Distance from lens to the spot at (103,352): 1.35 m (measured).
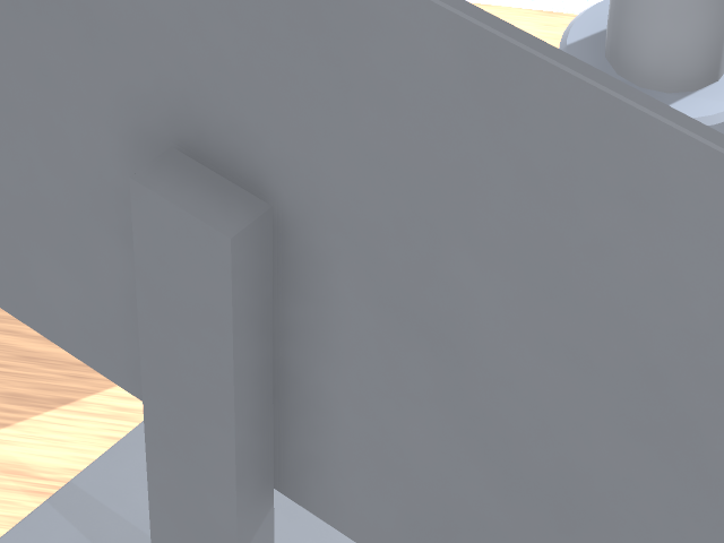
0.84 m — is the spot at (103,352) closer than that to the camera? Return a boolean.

false

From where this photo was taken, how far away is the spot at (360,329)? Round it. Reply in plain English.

Depth: 1.18 m.

